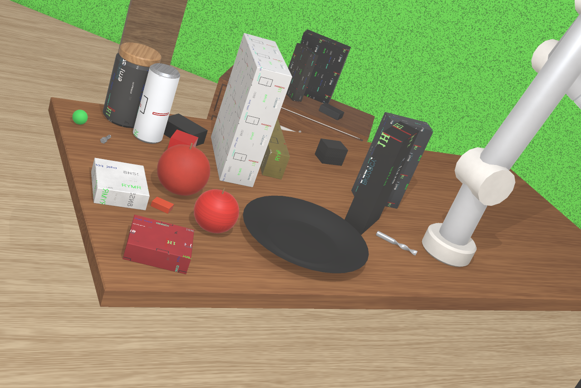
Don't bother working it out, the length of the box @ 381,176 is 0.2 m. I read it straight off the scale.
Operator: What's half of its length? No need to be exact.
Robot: 0.1 m
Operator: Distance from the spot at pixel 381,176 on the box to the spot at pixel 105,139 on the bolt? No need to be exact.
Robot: 0.5 m
